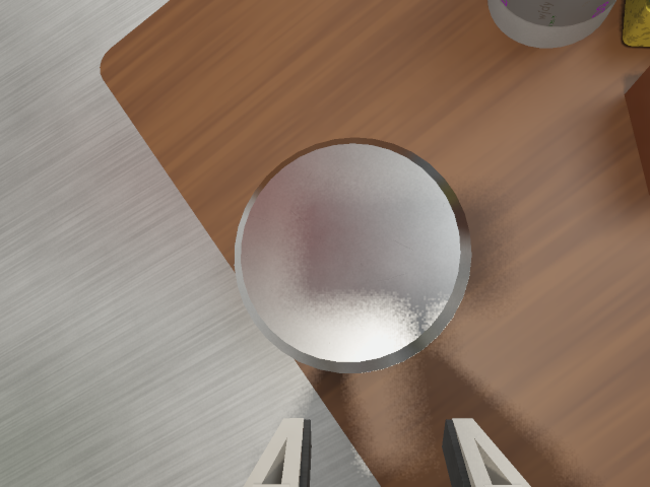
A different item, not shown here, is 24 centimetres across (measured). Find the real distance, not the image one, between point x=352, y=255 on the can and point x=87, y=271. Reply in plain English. About 13.4 centimetres.
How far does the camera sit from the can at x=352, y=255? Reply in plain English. That's 16.7 centimetres.
